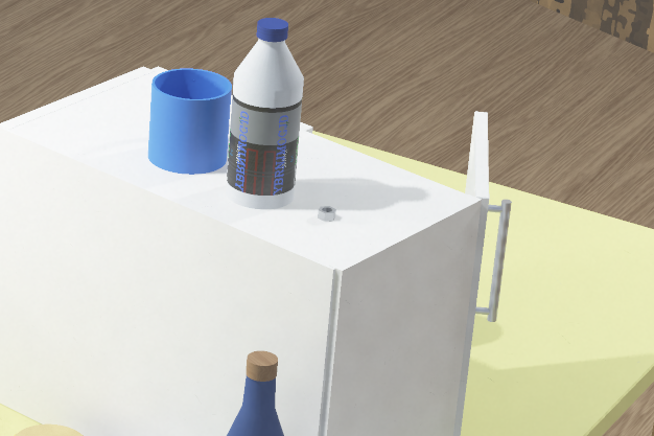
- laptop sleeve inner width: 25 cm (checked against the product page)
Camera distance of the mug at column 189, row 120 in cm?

274 cm

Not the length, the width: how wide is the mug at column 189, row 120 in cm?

8 cm

